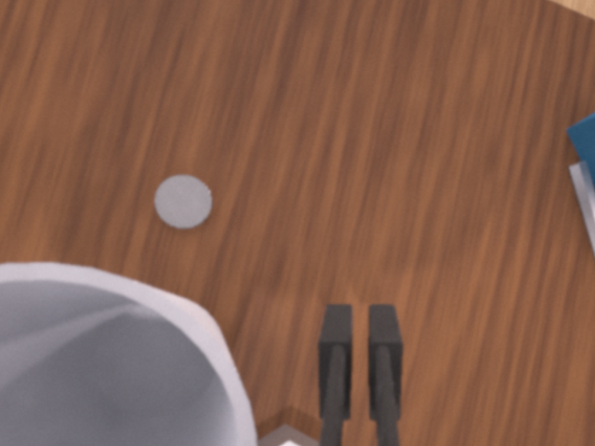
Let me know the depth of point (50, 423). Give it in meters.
about 0.144 metres

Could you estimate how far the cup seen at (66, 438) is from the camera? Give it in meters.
about 0.146 metres

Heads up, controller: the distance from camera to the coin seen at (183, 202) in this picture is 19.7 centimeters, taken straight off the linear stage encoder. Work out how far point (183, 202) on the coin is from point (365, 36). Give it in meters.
about 0.119 metres

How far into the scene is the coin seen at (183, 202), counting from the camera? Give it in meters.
0.197 metres

